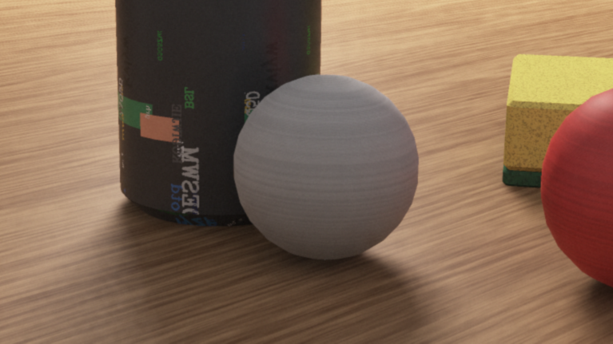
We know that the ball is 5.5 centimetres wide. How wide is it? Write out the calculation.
True size = 5.5 cm, as given
There's nothing to calculate: the width is 5.5 cm.
